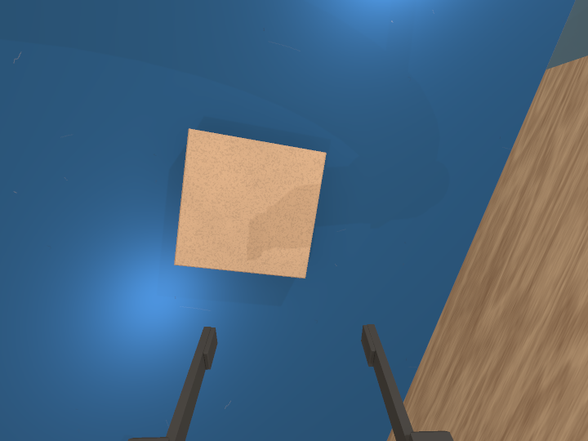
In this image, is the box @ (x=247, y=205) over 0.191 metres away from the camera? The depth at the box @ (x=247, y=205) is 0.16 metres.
no
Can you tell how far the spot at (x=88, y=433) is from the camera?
about 0.185 metres
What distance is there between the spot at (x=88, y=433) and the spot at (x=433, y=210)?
about 0.25 metres
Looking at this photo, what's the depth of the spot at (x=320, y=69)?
about 0.171 metres
